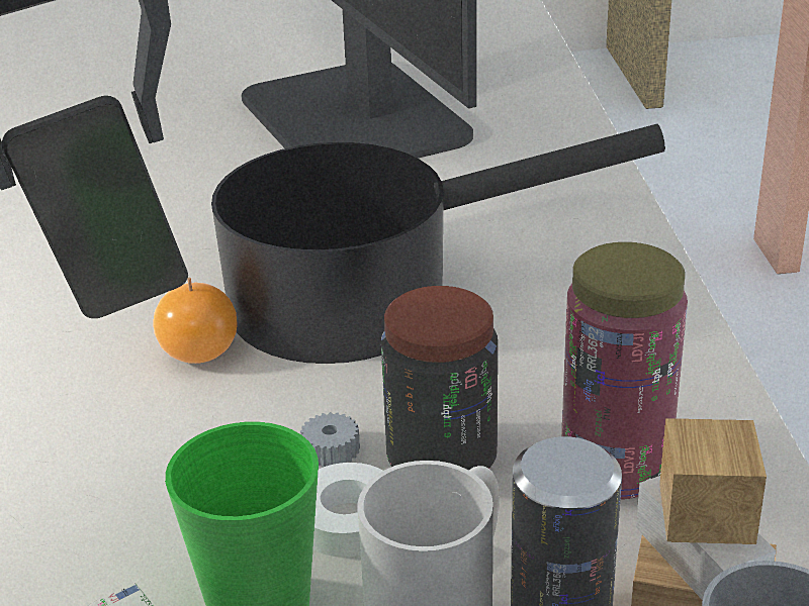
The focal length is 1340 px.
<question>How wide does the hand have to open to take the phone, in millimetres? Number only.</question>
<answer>68</answer>
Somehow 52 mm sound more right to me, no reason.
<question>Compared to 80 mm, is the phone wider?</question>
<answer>nope</answer>
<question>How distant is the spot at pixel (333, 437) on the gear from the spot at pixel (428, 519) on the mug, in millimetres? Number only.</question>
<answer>154</answer>
